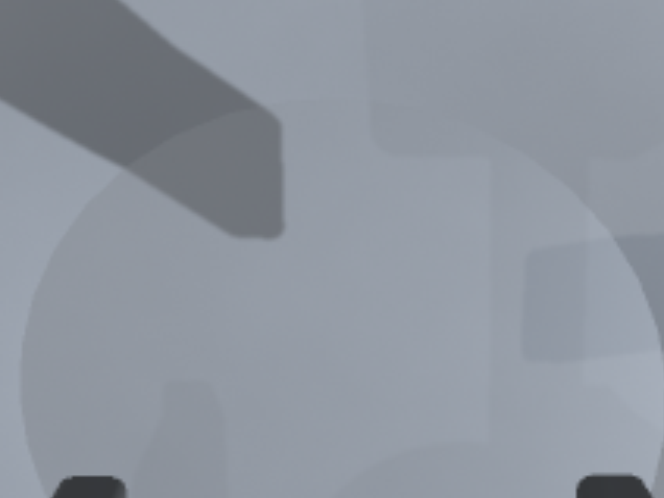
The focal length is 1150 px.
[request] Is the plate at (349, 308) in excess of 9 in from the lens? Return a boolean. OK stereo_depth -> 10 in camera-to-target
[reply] true
